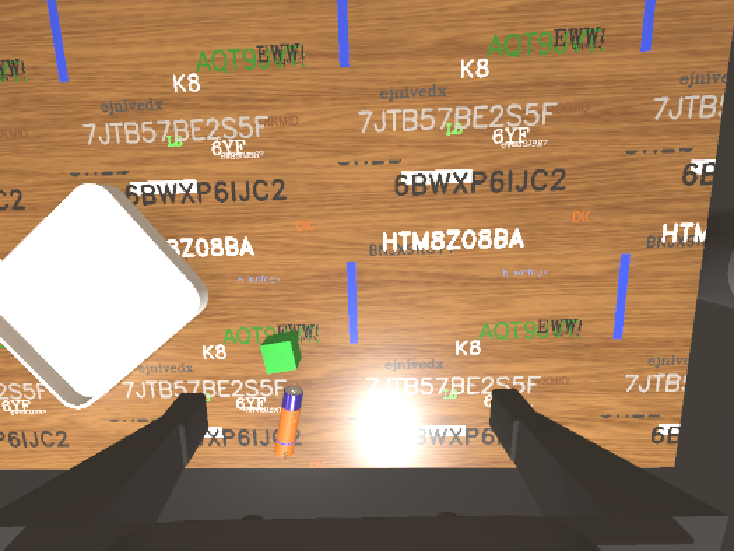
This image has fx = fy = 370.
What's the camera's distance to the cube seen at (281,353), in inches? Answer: 12.4 inches.
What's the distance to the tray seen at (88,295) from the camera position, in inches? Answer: 13 inches.
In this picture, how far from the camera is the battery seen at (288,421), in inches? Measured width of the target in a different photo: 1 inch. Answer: 13.3 inches.
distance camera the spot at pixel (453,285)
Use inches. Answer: 13.1 inches.
